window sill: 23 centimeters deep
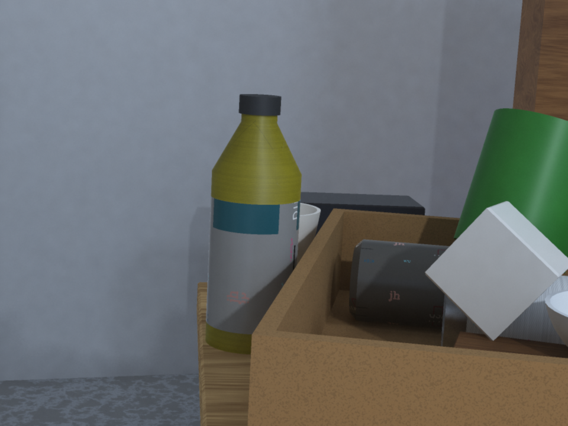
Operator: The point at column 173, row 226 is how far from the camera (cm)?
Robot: Approximately 323.6 centimeters.
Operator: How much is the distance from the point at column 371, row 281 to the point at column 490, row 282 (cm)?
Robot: Approximately 16 centimeters.
